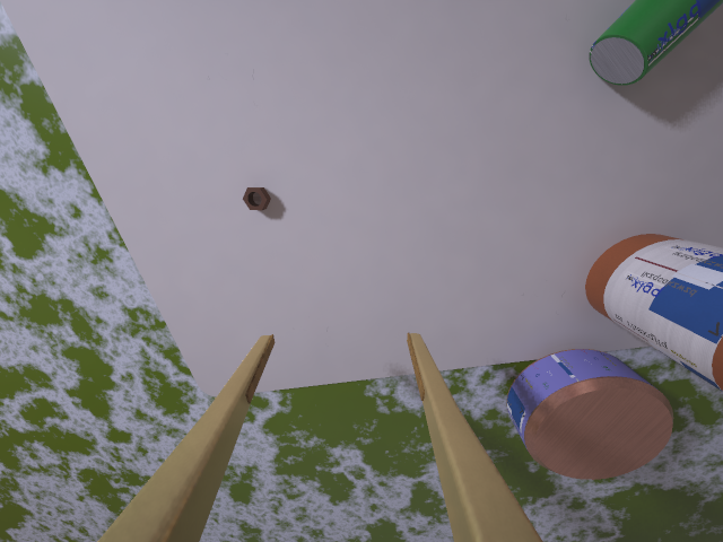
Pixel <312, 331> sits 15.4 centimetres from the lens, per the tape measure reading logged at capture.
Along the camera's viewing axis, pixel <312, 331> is 15.4 centimetres out.
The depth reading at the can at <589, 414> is 12.6 centimetres.
